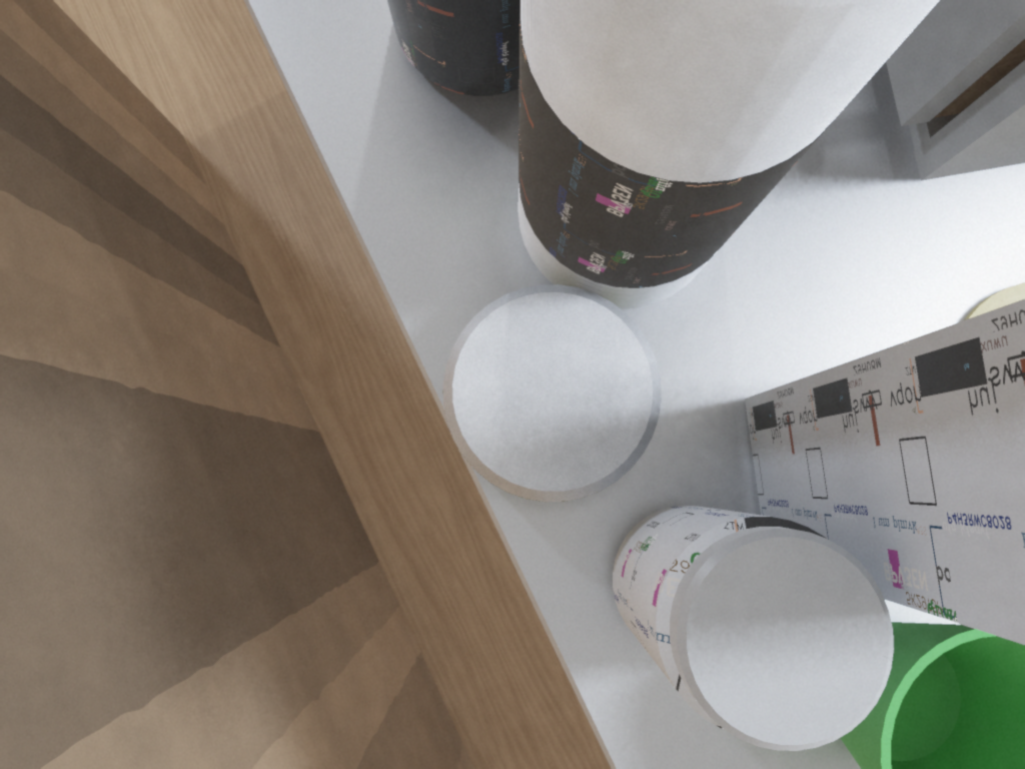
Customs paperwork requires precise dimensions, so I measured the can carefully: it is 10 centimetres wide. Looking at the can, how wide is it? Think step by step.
Physical span = 10.0 cm (as stated)
Answer: 10.0 cm
